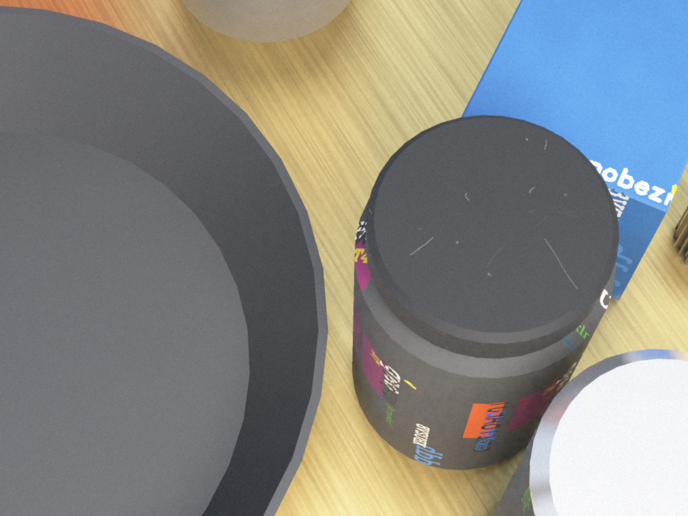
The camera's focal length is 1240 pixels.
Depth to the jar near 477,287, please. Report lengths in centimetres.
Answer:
30.7 centimeters.
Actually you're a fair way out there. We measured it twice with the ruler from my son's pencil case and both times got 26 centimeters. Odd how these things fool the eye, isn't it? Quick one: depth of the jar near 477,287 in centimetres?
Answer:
26 centimeters.
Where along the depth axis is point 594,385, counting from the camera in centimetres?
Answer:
24.9 centimeters.
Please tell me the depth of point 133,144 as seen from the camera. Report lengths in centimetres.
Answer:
37.9 centimeters.
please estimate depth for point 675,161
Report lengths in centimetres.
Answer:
31.9 centimeters.
